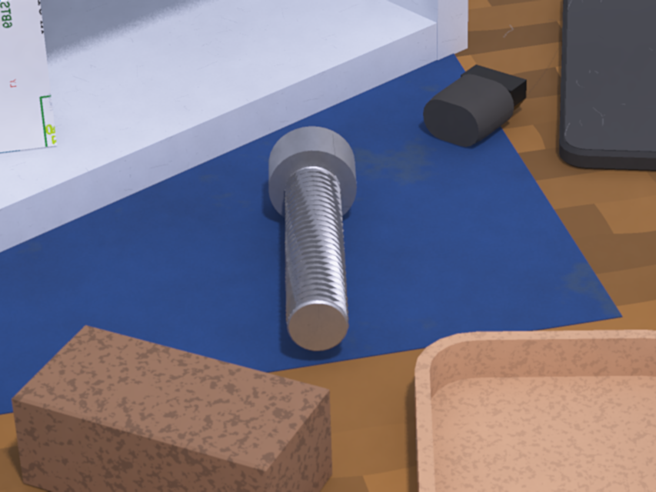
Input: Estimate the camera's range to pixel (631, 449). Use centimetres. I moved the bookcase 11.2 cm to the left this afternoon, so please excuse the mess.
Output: 57
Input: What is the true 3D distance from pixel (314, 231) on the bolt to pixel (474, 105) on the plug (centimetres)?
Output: 11.6
